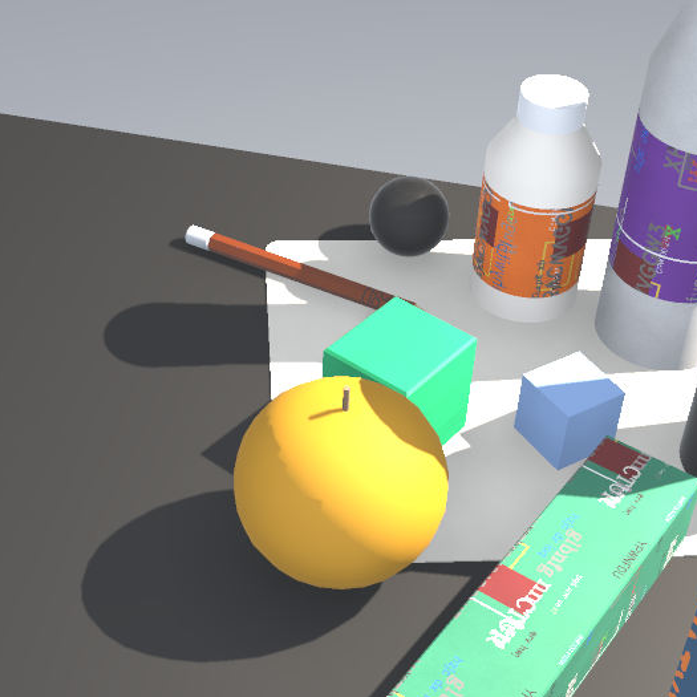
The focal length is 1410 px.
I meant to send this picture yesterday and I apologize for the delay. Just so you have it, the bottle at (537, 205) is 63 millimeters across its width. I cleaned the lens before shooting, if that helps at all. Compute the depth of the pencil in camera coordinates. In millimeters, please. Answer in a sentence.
The depth is 846 millimeters.

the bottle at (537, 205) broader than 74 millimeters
no

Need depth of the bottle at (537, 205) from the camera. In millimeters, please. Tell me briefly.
Depth: 778 millimeters.

